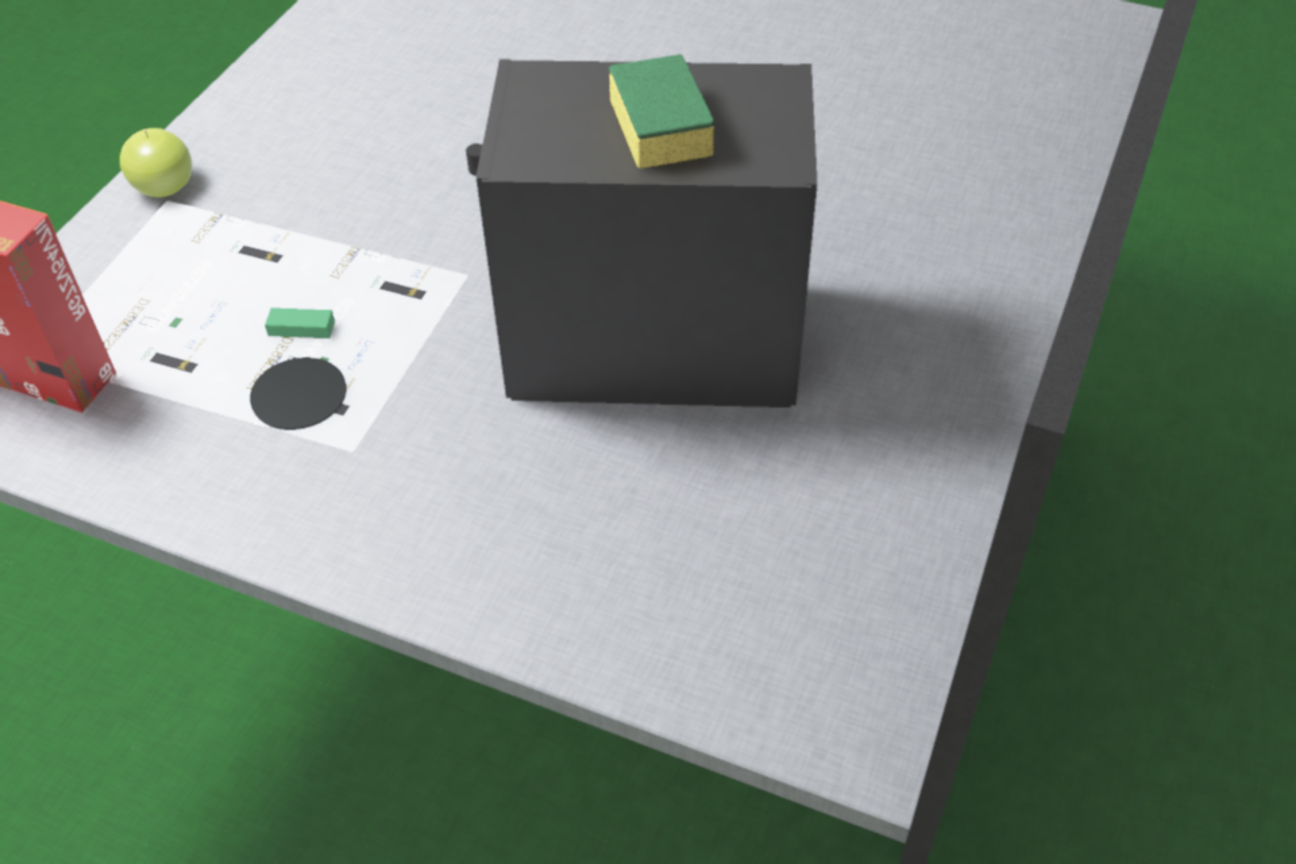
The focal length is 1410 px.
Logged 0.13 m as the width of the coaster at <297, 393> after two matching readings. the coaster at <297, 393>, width The answer is 0.13 m.
